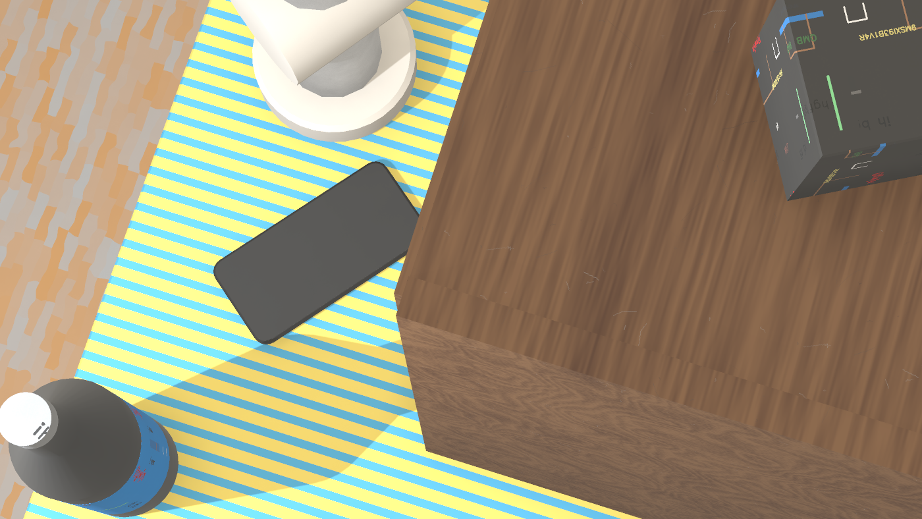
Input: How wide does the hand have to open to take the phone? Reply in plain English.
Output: Around 7.4 centimeters across.
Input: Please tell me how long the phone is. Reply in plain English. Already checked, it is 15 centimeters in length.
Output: The answer is 15 centimeters.
